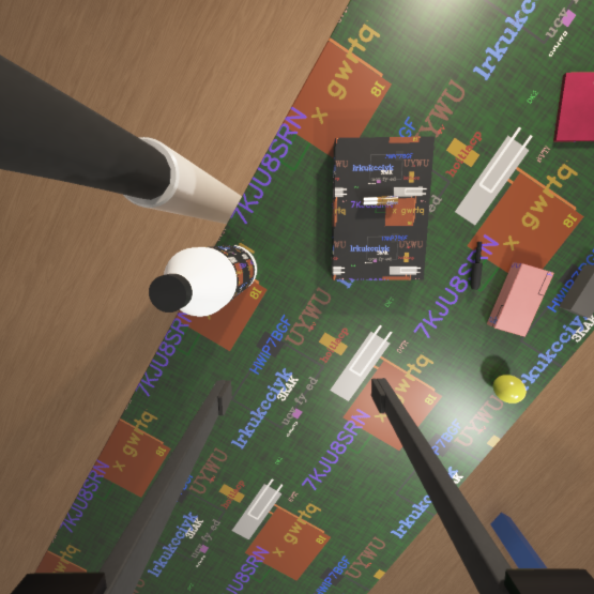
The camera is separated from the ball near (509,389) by 17 inches.
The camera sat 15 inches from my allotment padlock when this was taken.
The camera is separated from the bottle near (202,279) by 10 inches.
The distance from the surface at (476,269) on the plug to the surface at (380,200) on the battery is 7 inches.
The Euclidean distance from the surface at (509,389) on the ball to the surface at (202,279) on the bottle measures 17 inches.
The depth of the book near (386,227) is 16 inches.
